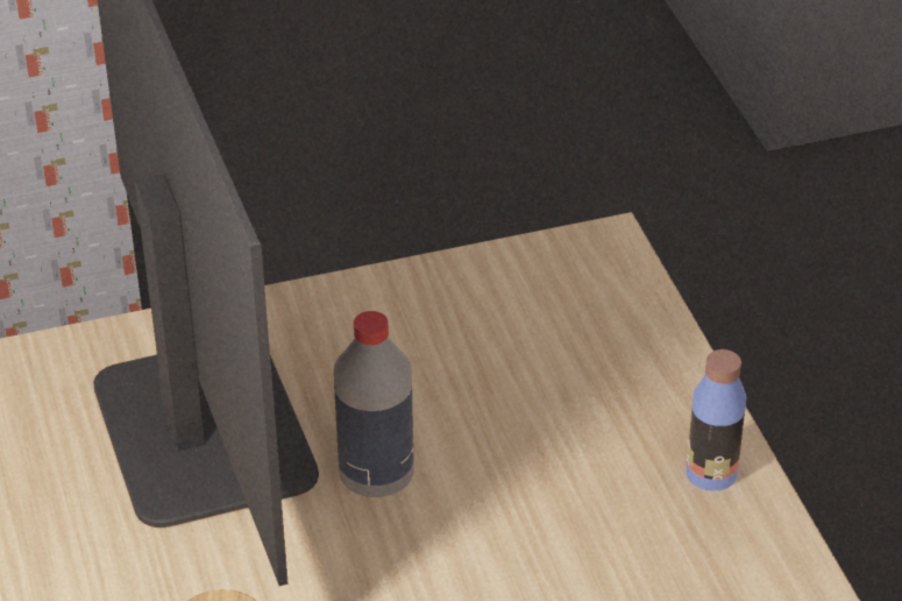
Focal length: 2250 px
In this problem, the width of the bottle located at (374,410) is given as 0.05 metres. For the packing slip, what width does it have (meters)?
The true width of the bottle located at (374,410) is 0.05 metres.
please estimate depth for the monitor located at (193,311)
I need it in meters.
Along the camera's viewing axis, the monitor located at (193,311) is 1.45 metres out.
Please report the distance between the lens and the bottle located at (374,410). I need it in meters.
In camera coordinates, the bottle located at (374,410) has a depth of 1.46 metres.
